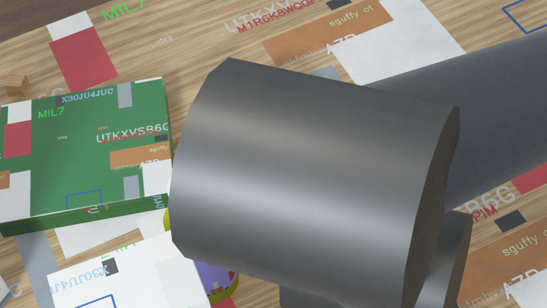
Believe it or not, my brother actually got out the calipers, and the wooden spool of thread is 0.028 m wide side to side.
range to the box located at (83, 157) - 0.942 m
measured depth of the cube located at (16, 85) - 1.023 m
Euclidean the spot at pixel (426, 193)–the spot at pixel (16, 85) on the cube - 0.699 m
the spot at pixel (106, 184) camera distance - 0.917 m
